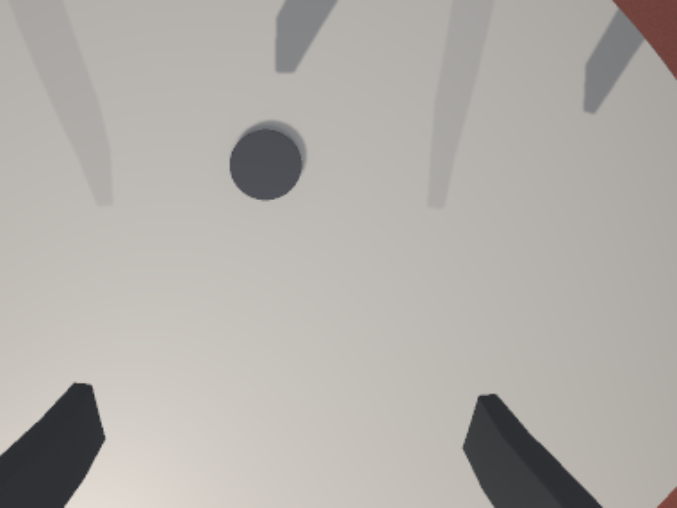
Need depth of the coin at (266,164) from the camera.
0.14 m
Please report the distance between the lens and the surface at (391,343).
0.168 m
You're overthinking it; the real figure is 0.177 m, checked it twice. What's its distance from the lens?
0.177 m
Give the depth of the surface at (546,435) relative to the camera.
0.207 m
